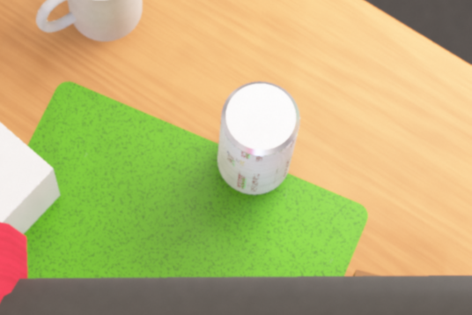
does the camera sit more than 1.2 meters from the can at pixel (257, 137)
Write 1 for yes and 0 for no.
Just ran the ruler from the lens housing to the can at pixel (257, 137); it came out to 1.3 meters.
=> 1
